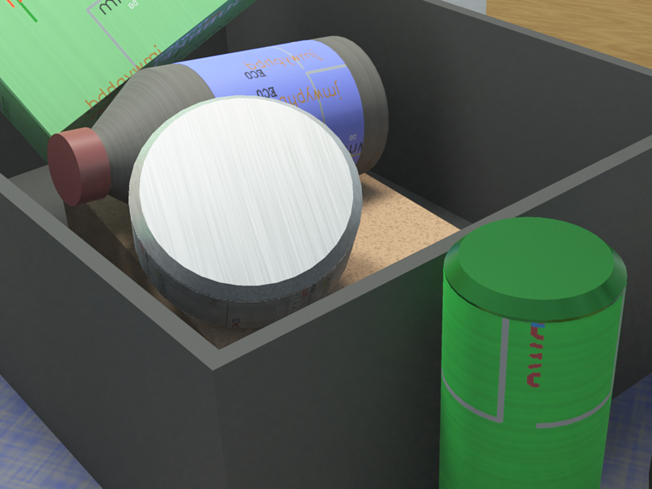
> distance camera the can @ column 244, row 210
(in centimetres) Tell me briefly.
Looks like 37.5 centimeters.
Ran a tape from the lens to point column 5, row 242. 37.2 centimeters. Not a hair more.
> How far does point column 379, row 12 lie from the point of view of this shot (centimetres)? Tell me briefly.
Depth: 53.2 centimeters.
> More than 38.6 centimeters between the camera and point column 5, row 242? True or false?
False.
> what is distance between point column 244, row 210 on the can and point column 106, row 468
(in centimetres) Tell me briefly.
I get 10.8 centimeters.
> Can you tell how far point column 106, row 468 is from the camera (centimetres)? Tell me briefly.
The depth is 37.5 centimeters.
